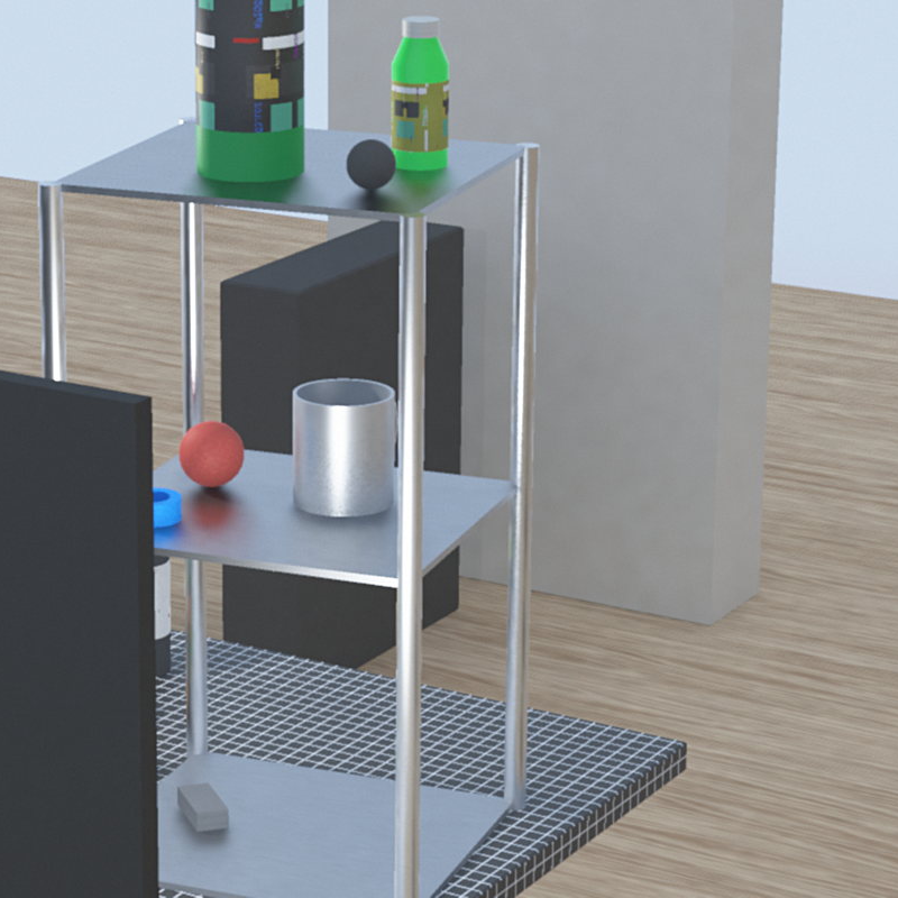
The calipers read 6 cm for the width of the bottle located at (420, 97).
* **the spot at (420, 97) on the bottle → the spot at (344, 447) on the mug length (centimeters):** 40
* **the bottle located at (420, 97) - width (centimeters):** 6
